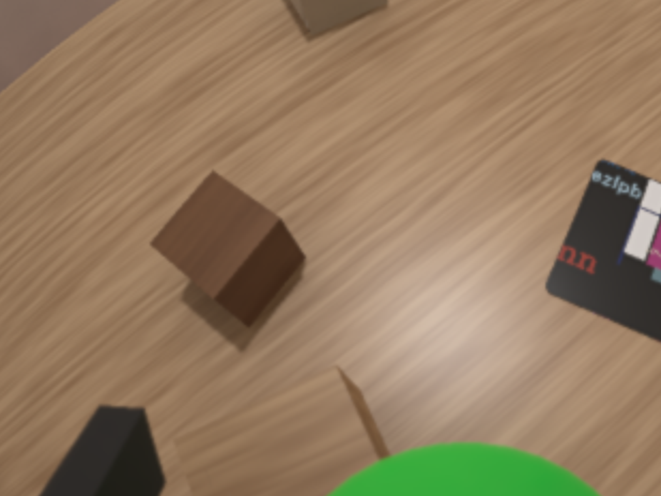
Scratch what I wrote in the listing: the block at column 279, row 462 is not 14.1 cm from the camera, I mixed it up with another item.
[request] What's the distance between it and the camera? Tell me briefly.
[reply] Estimated at 14.5 cm.
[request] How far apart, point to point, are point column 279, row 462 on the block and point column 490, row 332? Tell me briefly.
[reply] roughly 7.7 cm
